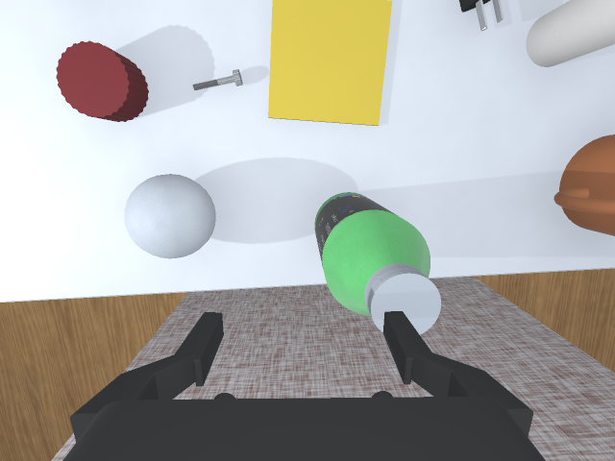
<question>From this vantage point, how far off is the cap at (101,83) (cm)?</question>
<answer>23.3 centimetres</answer>
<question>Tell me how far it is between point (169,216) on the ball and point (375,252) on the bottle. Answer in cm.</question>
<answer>14.7 centimetres</answer>
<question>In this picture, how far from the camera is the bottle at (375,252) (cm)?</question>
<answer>15.7 centimetres</answer>
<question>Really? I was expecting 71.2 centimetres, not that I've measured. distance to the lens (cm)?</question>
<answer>15.7 centimetres</answer>
